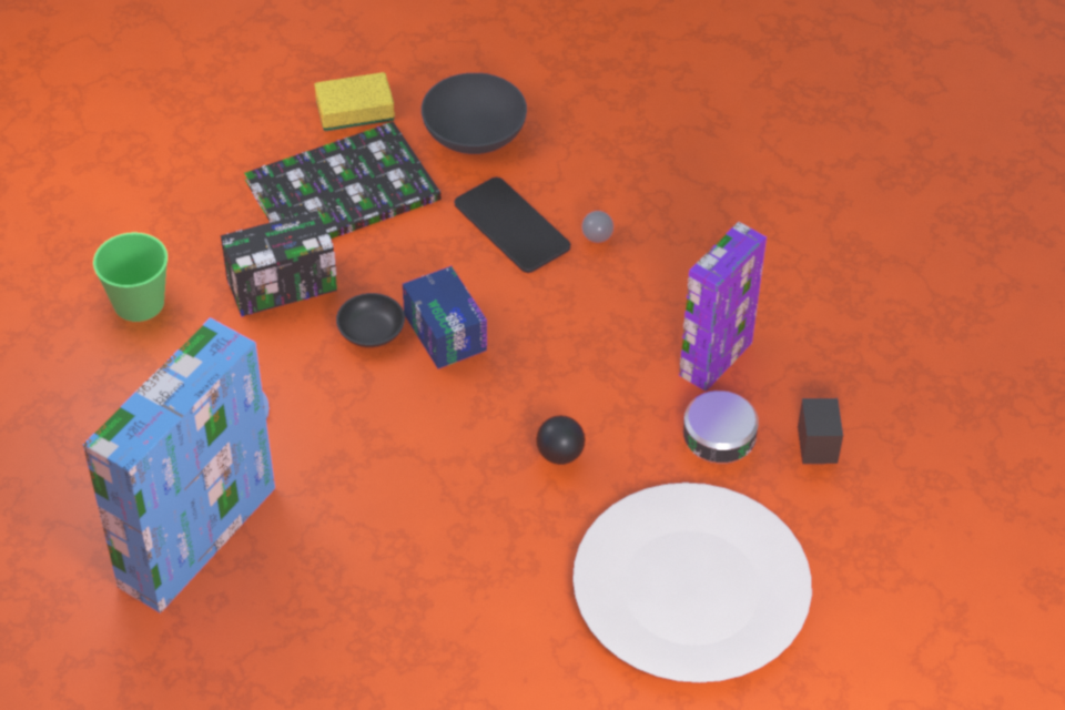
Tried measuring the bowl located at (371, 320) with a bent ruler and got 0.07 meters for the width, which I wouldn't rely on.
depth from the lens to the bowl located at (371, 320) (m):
2.63
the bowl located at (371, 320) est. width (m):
0.08
